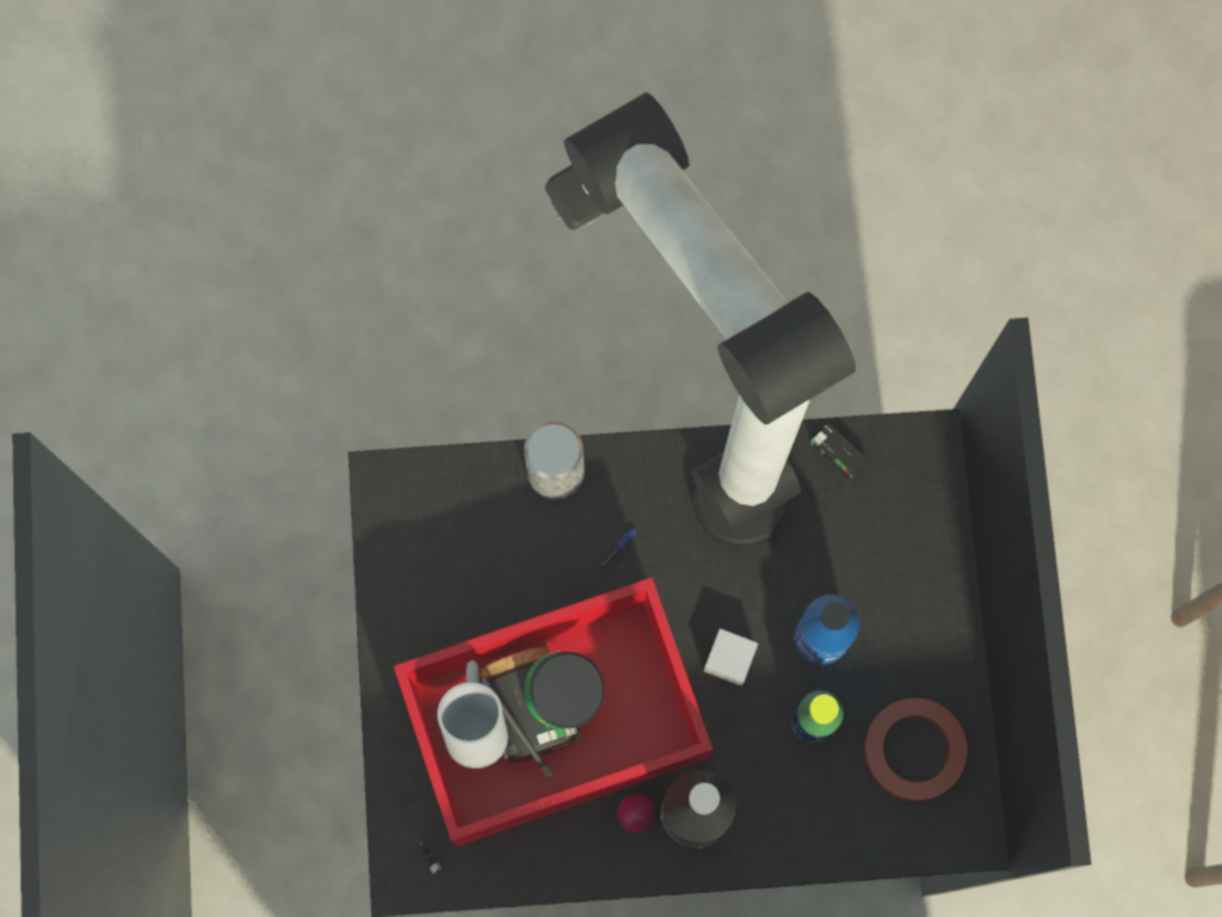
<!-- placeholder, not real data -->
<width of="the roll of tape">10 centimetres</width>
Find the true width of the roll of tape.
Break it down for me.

Depth ≈ 261.1 cm
Opposite edges: (864, 749), (966, 749)
Size in pixels = 966 - 864 = 102 px
Focal length ≈ 2310 px
Physical size = depth · size in pixels / focal length = 261.1 · 102 / 2310 = 11.5 cm
